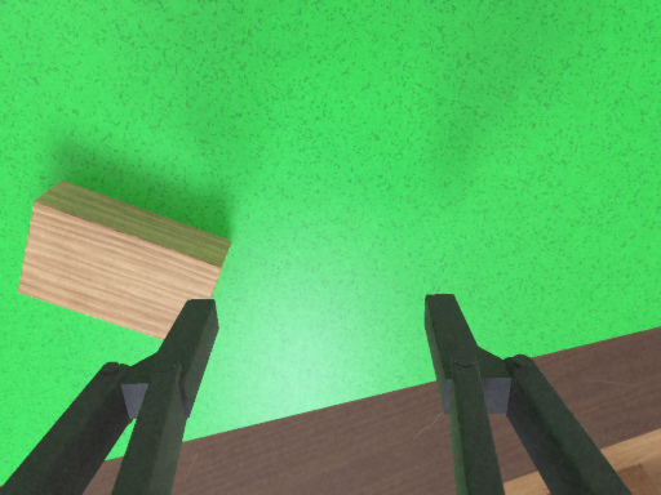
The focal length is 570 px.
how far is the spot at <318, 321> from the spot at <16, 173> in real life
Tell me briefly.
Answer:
Approximately 13 cm.
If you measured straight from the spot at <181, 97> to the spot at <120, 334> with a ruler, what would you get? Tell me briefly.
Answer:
That's roughly 11 cm.
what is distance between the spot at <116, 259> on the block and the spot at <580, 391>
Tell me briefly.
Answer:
I get 21 cm.
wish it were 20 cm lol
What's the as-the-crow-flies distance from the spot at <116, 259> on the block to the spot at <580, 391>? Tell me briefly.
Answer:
About 21 cm apart.
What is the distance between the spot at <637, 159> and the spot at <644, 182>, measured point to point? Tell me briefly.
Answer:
Approximately 1 cm.
